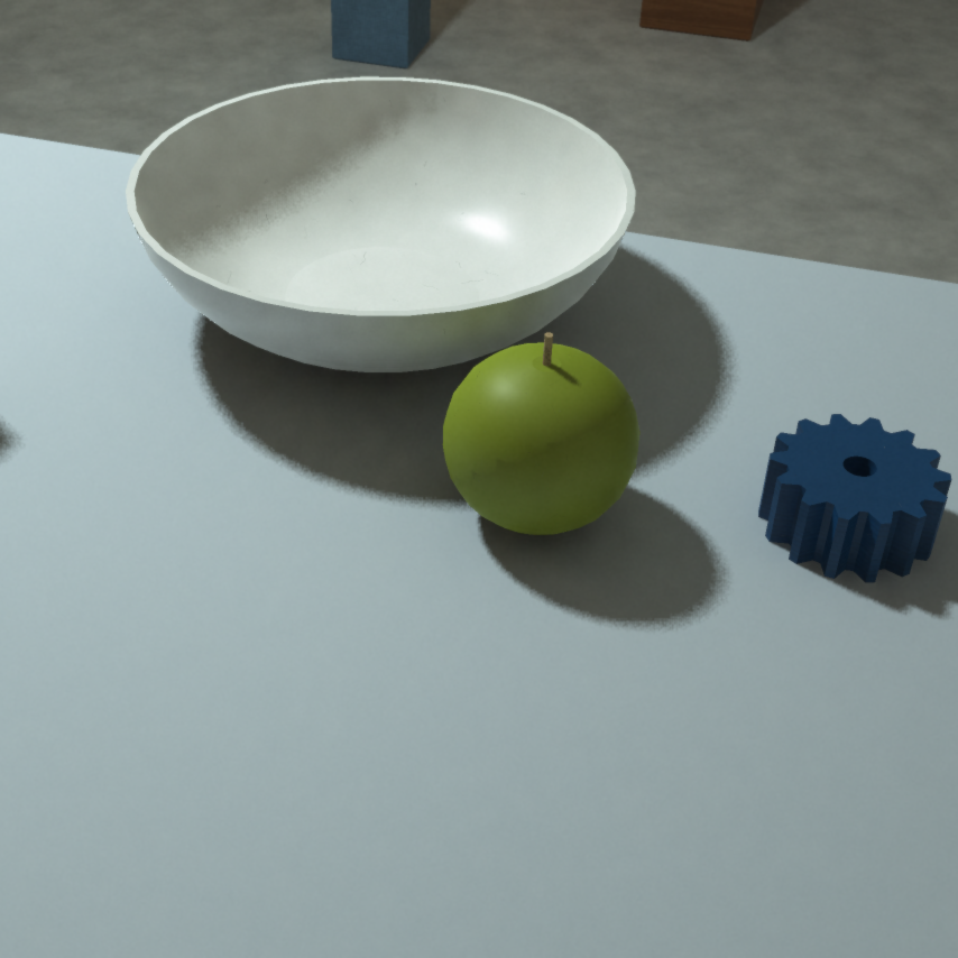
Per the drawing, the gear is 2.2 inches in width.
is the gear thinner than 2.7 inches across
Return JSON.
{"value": true}

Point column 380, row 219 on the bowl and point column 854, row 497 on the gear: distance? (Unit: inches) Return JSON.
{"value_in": 10.2}

